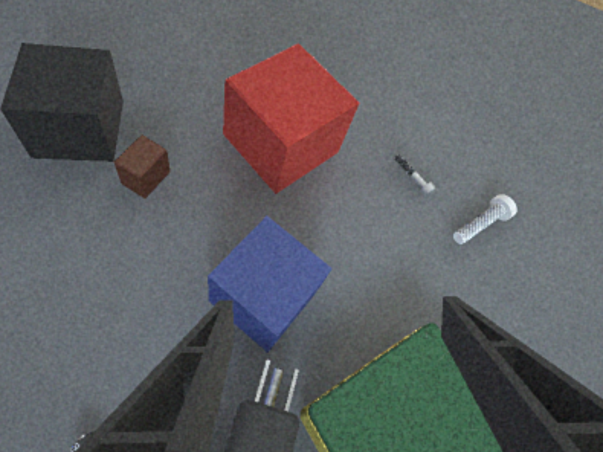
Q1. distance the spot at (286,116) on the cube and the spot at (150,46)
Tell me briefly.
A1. I'd say 13 cm.

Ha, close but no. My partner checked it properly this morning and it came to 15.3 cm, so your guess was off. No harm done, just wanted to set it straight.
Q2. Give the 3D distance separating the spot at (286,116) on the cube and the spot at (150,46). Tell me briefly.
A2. You said it's 15.3 cm.

